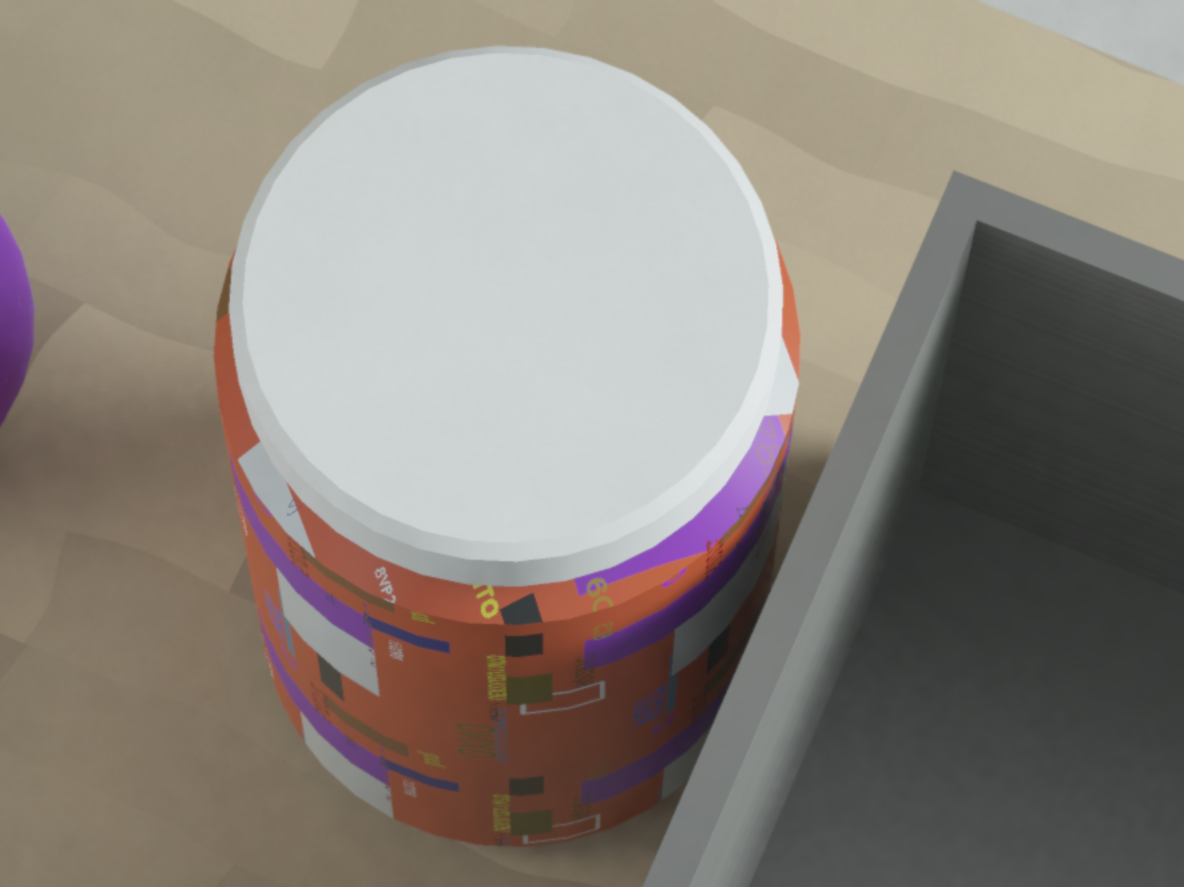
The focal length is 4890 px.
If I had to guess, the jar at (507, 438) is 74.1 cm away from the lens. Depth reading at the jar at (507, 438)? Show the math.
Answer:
Real span ≈ 8.1 cm
Edges: (234, 488), (795, 402)
Apparent span = √((795 − 234)² + (488 − 402)²) = 568 px
Depth = focal length × real span ÷ apparent span = 4890 × 8.1 ÷ 568 = 69.7 cm
